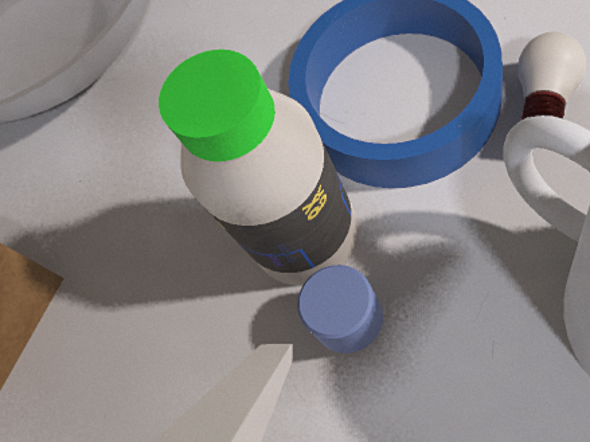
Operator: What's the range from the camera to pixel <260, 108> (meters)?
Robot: 0.184 m, roughly.
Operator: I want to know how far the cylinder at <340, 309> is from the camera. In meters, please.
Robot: 0.228 m.
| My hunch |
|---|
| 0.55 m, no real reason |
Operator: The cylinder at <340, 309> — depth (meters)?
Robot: It's about 0.228 m away.
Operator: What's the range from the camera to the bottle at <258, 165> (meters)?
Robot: Depth: 0.195 m.
